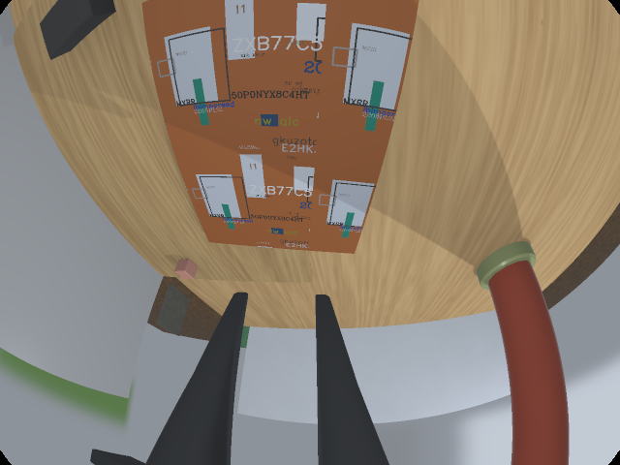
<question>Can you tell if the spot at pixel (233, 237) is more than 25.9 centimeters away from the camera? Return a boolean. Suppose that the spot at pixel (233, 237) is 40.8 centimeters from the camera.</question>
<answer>True</answer>
